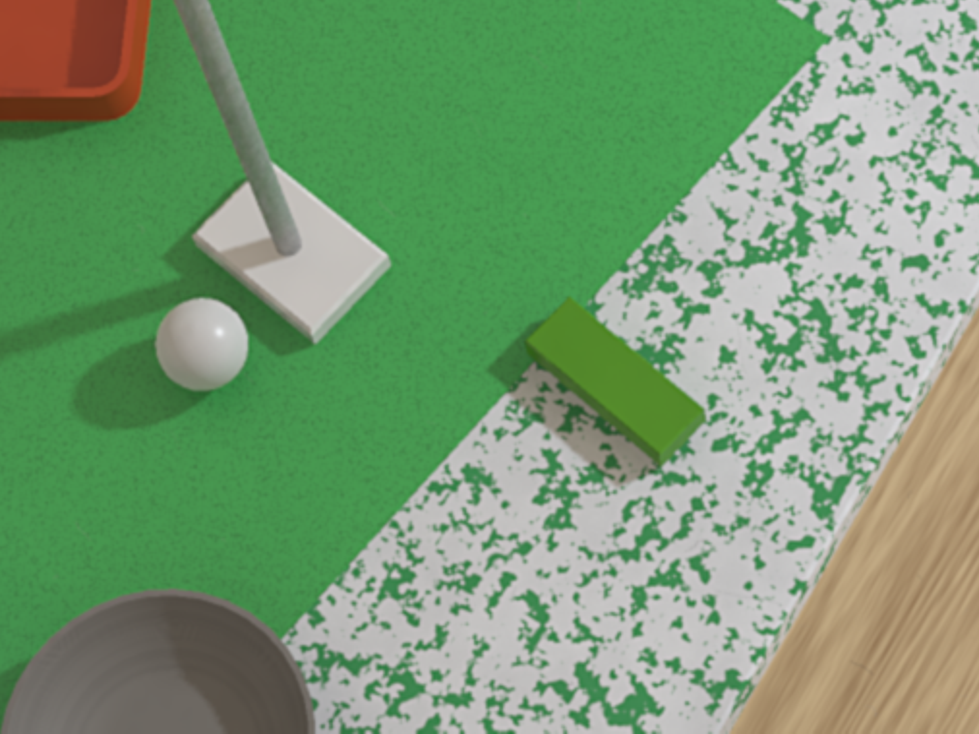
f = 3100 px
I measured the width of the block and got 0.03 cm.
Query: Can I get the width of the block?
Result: Roughly 0.03 m. The 0.03 cm figure must have the wrong number or unit.
